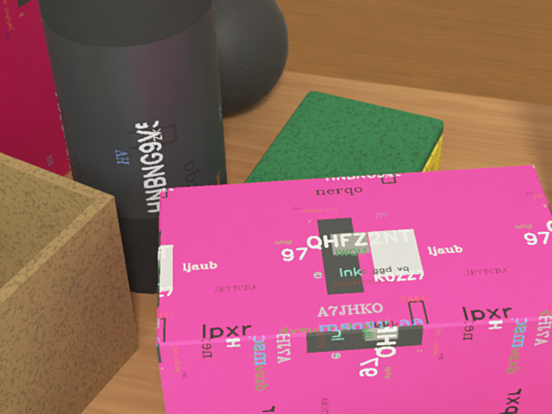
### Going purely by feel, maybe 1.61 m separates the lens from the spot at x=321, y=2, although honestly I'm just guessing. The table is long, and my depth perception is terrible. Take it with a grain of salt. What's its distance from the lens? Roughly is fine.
2.04 m

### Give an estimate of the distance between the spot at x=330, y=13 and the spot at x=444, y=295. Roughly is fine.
1.72 m

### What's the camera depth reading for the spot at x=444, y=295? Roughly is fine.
0.33 m

